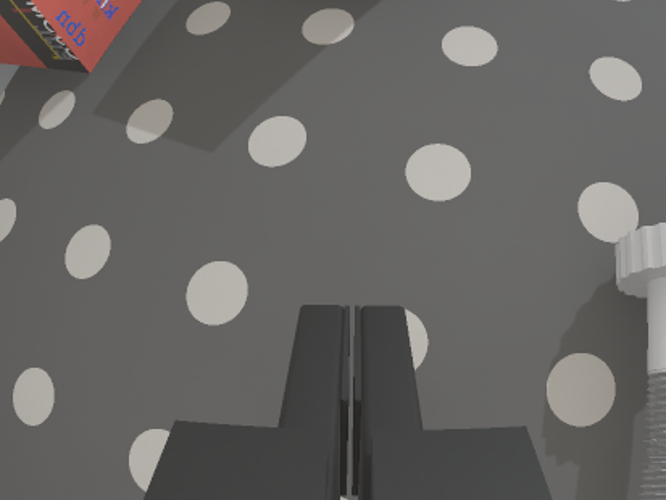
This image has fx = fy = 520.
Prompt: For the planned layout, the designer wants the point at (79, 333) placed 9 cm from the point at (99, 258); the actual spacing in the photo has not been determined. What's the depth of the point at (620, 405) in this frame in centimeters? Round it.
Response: 10 cm

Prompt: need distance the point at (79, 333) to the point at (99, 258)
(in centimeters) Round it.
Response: 2 cm

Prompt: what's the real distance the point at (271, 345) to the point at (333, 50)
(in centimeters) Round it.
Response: 9 cm

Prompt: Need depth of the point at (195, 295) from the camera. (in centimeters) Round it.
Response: 13 cm

